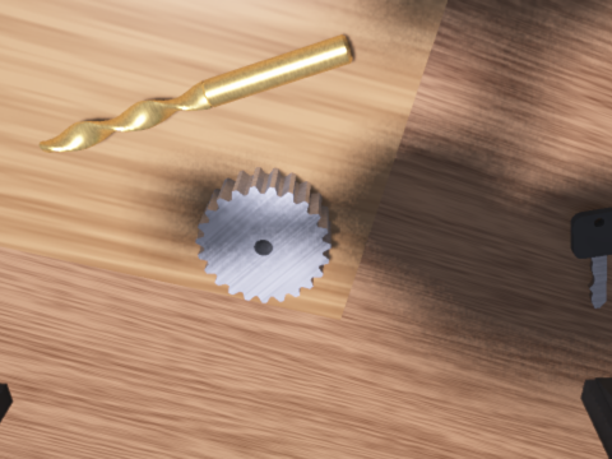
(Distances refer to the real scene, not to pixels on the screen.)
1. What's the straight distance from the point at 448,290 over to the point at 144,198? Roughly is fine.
The distance is about 13 centimeters.
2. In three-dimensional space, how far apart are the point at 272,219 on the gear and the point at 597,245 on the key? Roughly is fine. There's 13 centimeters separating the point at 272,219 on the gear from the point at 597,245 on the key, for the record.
Based on your figure, 13 centimeters.
